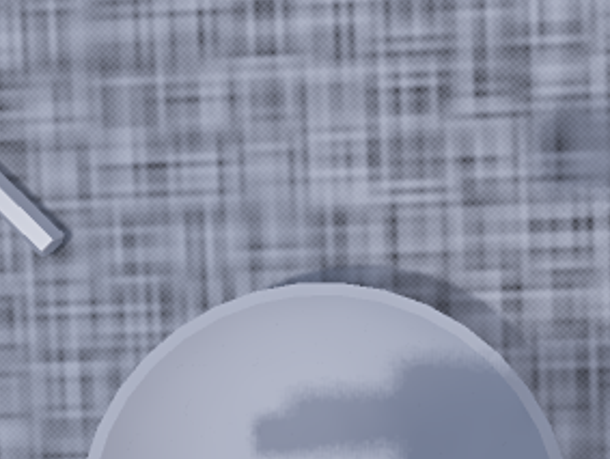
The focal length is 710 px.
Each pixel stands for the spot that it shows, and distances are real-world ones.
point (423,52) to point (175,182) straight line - 80 millimetres
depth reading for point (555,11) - 206 millimetres
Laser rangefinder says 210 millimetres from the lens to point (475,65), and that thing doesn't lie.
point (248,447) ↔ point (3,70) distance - 133 millimetres
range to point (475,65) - 210 millimetres
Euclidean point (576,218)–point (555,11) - 60 millimetres
